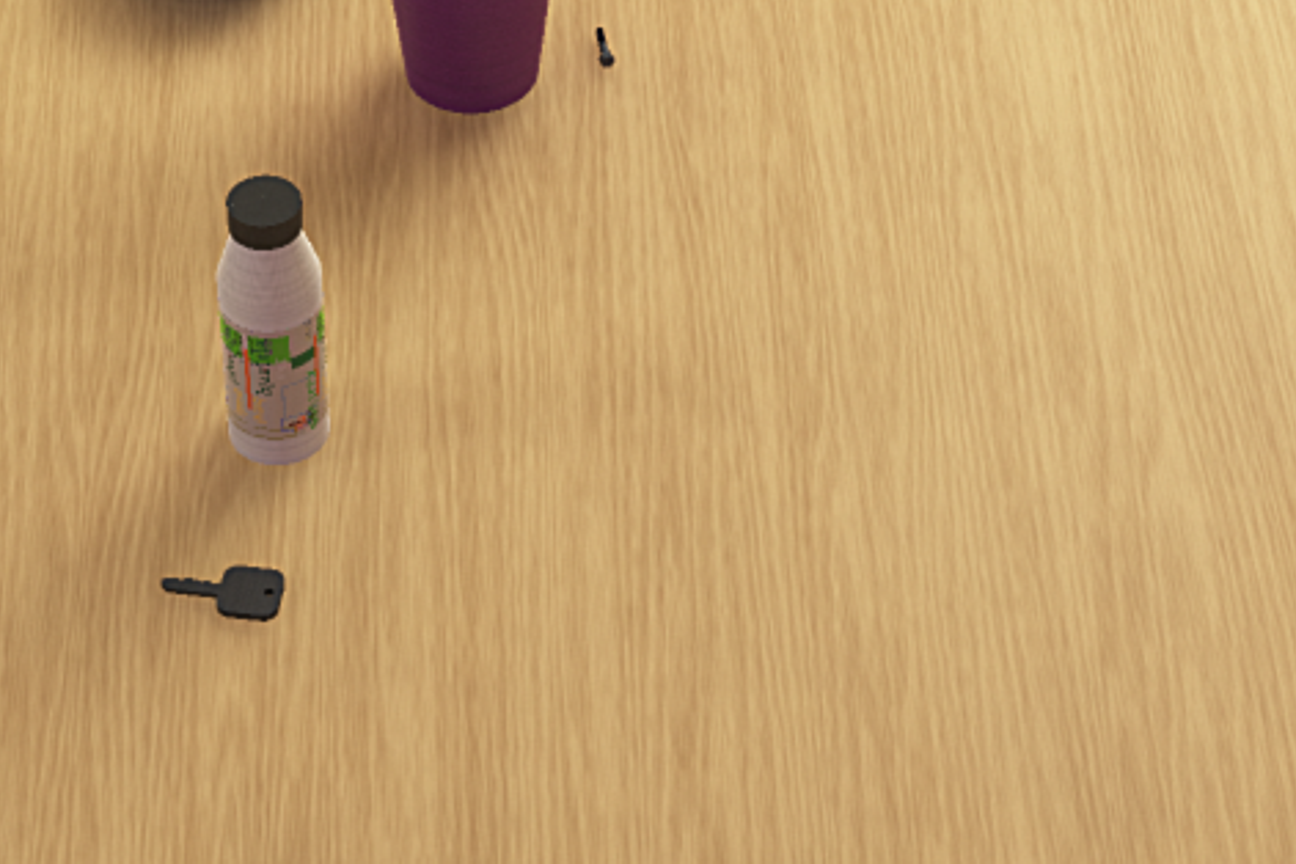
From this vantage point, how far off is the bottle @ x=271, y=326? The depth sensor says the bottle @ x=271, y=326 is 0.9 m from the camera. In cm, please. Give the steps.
Distance from the camera: about 90.0 cm (your figure)
There's nothing to calculate: the depth is 90.0 cm.
